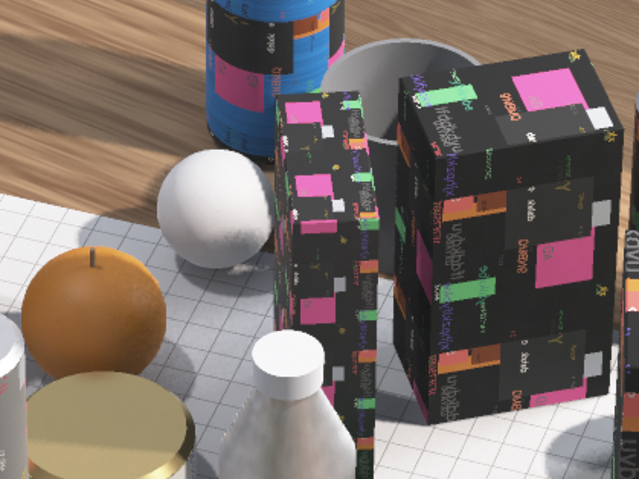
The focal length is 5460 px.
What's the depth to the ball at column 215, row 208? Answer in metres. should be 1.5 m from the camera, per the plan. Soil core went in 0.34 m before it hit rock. Roughly 2.58 m.
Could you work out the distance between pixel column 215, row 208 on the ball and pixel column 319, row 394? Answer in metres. Roughly 0.29 m.
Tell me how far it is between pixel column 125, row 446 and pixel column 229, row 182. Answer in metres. Roughly 0.17 m.
